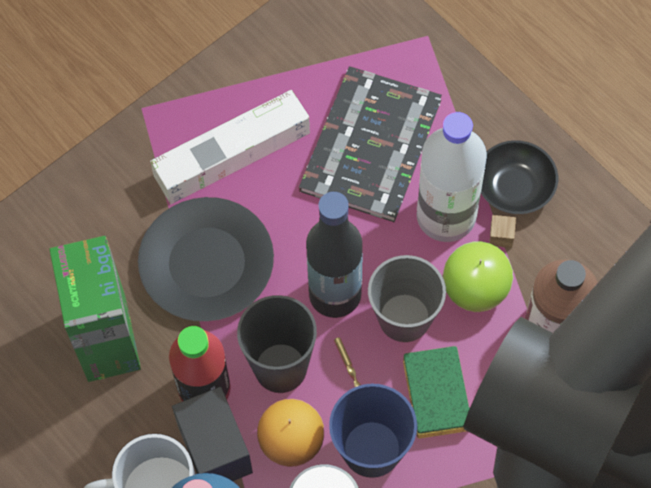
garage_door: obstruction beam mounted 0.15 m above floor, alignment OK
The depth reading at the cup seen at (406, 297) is 1.86 m.
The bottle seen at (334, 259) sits 1.72 m from the camera.
